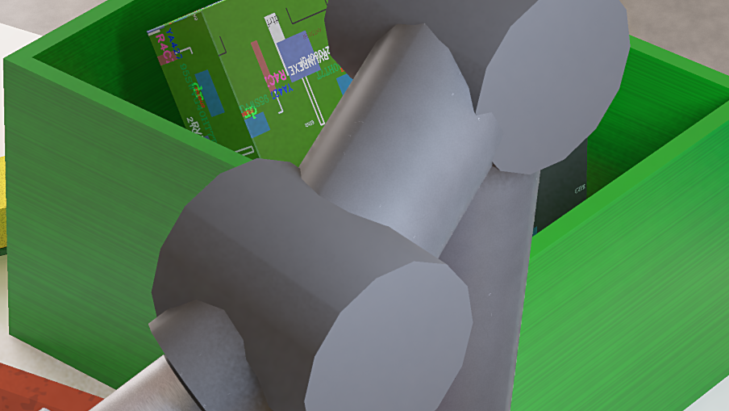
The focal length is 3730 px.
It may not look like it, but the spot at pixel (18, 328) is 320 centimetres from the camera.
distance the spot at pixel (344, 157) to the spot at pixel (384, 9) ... 13 centimetres.
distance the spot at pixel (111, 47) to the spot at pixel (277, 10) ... 15 centimetres.
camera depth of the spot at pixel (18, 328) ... 320 centimetres.
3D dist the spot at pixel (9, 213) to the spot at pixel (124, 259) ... 13 centimetres.
